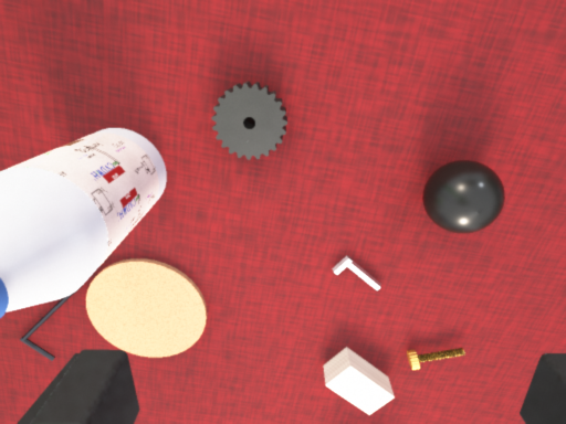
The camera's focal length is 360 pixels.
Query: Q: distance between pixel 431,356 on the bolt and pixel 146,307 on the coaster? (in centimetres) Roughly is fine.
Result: 22
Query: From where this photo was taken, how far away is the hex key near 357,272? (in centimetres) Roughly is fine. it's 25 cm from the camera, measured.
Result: 25
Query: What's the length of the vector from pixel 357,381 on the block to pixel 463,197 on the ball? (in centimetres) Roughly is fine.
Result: 16
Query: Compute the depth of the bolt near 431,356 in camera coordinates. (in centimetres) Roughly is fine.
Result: 28
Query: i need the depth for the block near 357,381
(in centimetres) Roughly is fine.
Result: 27
